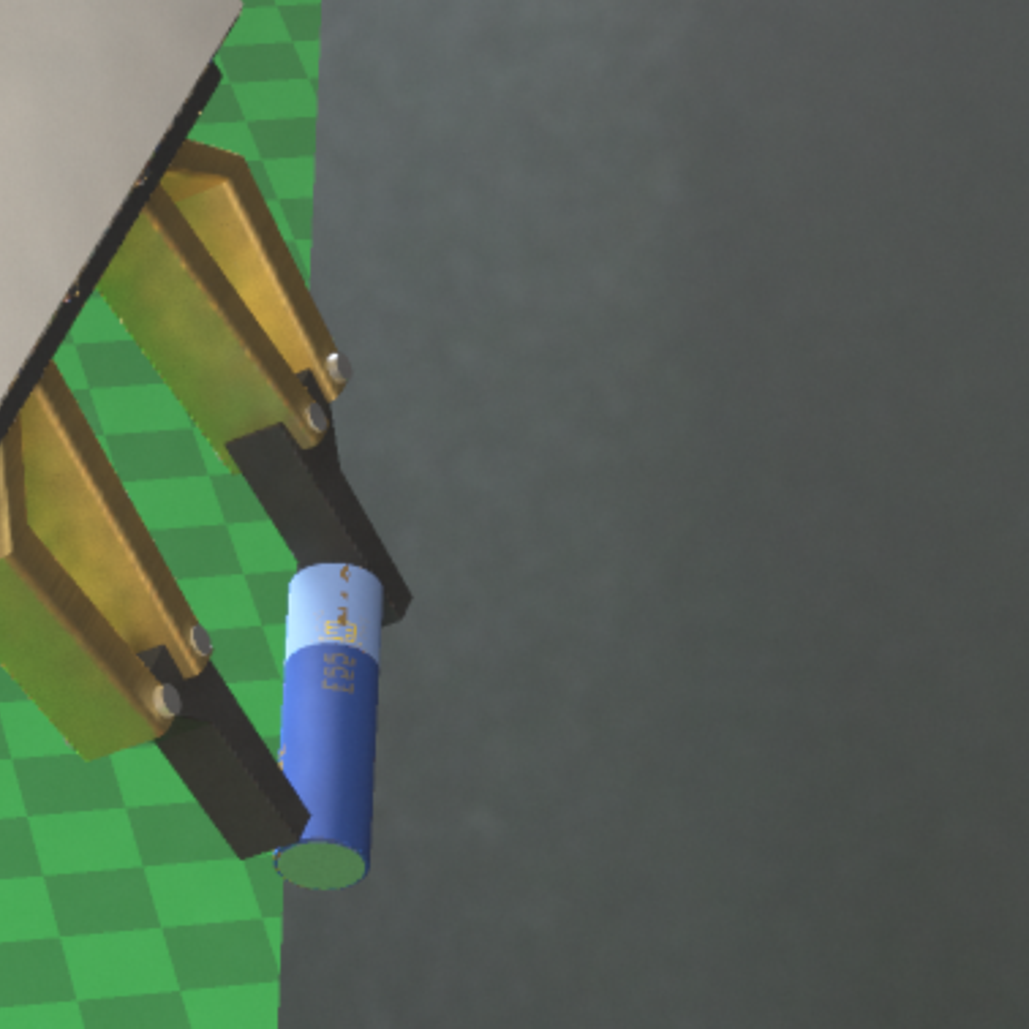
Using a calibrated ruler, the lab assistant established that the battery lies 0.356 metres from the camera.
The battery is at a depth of 0.356 metres.
